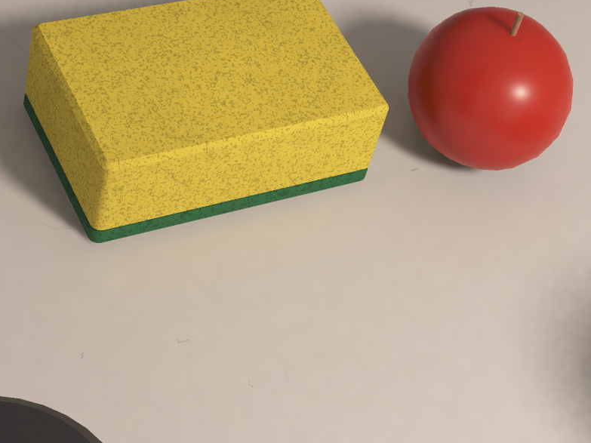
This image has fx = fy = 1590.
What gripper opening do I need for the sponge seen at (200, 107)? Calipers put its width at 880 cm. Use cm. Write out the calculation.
880 cm can't be right, so I'll go by the picture.
Distance from the camera ≈ 58.0 cm
Edges: (181, 1), (231, 211)
Size in the image = √((231 − 181)² + (211 − 1)²) = 216 px
Physical size = distance from the camera × size in the image ÷ focal length = 58.0 × 216 ÷ 1590 = 7.9 cm
